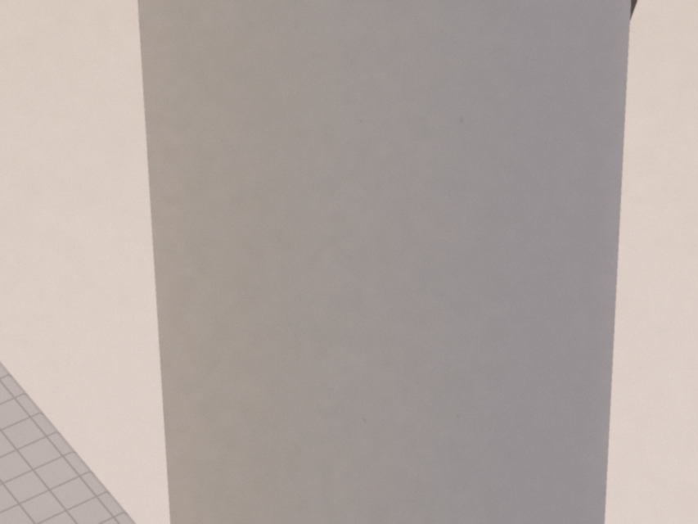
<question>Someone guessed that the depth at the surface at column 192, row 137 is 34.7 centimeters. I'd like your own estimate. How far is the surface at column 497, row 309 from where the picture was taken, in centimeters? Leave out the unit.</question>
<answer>43.5</answer>
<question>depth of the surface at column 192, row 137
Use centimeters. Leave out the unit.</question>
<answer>42.8</answer>
